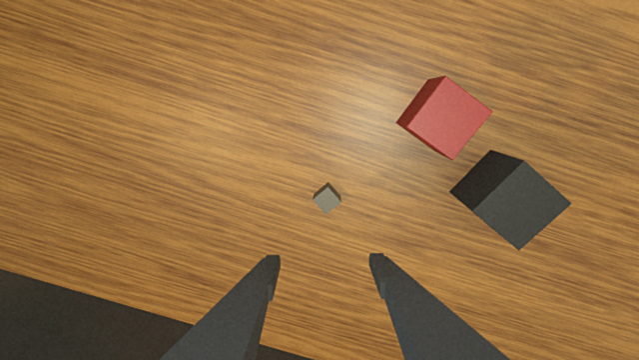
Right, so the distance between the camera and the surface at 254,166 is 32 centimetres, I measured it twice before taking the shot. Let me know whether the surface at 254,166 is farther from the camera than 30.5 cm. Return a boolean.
True
